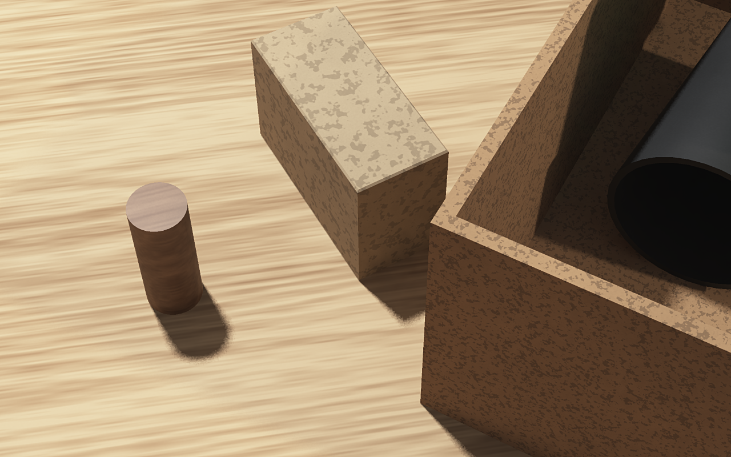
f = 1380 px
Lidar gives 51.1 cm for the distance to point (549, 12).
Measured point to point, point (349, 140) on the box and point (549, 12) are 13.2 cm apart.
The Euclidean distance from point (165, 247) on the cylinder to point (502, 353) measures 10.5 cm.
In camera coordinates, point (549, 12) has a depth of 51.1 cm.
